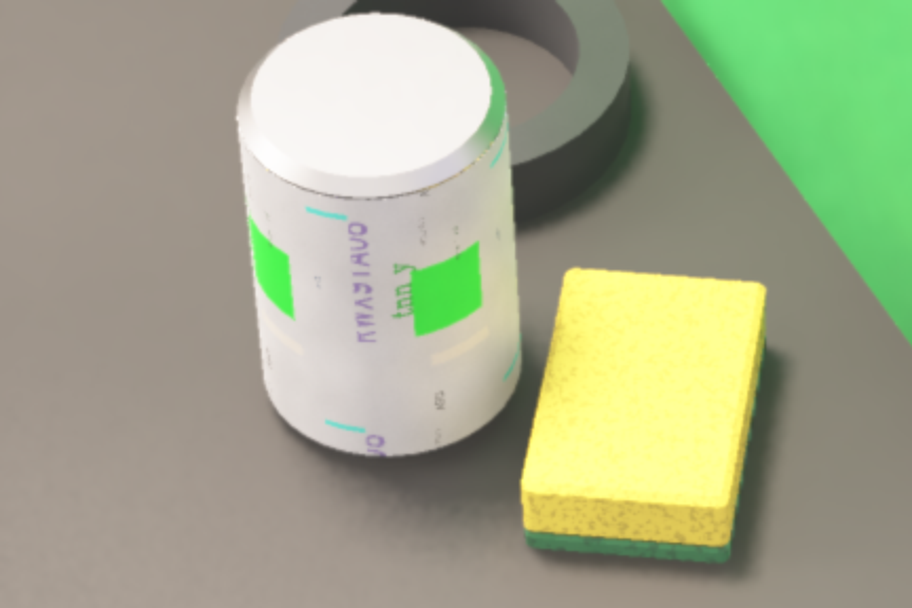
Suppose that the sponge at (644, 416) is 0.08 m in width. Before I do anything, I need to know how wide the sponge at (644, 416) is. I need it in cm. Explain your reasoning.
Physical size = 8.0 cm (from the question)
There's nothing to calculate: the width is 8.0 cm.
